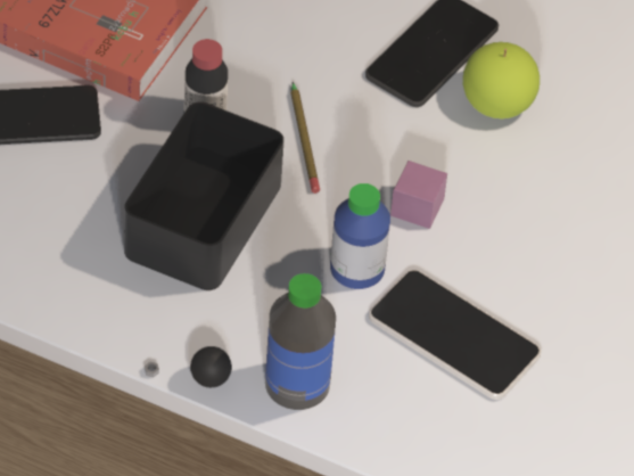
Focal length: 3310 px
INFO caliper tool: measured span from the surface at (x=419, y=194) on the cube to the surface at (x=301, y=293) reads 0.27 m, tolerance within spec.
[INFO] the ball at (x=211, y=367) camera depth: 3.15 m.
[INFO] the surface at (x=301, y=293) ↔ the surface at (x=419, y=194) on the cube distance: 0.27 m.
